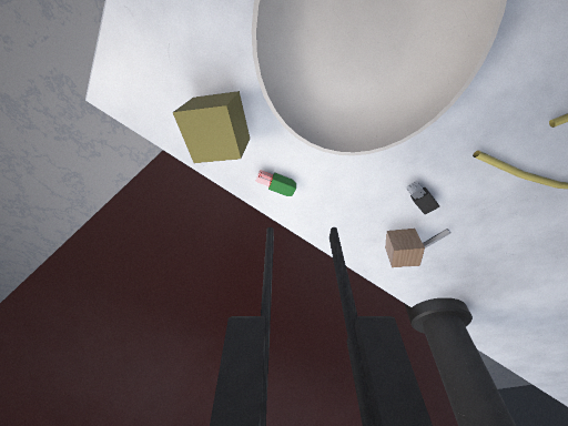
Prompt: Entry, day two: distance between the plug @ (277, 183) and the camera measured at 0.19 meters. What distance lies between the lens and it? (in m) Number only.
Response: 0.19

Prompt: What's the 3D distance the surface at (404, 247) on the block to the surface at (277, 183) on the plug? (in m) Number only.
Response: 0.13

